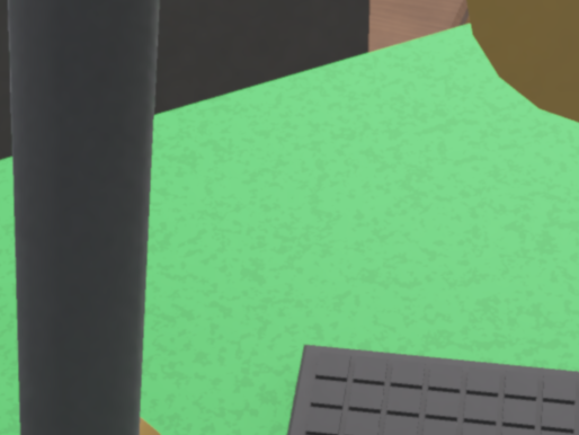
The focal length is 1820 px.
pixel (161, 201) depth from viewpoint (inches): 41.2
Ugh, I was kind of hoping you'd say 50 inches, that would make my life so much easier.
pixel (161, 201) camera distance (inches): 41.2
